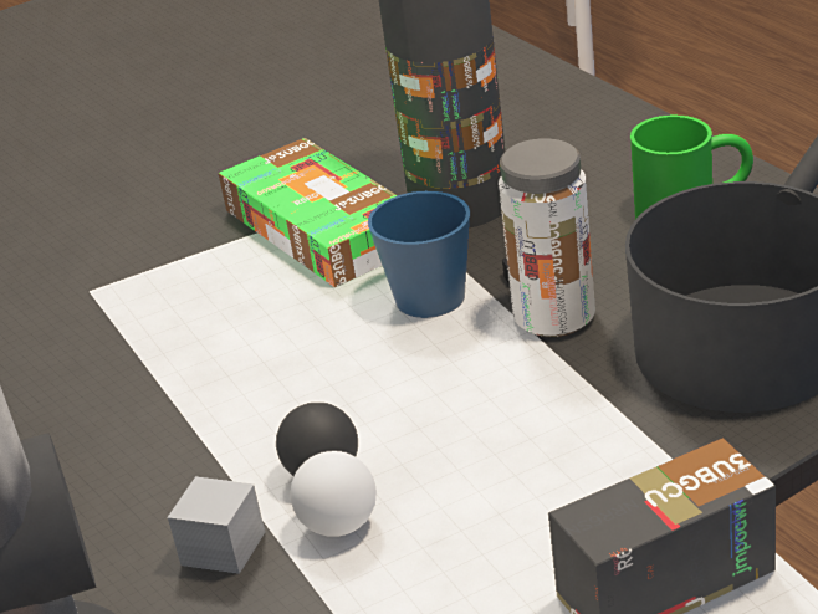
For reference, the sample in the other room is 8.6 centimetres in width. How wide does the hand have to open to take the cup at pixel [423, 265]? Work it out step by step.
Distance ≈ 135.0 cm
Edges: (378, 254), (466, 254)
Size in the image = 466 - 378 = 88 px
Focal length ≈ 1750 px
Actual size = distance × size in the image / focal length = 135.0 × 88 / 1750 = 6.8 cm
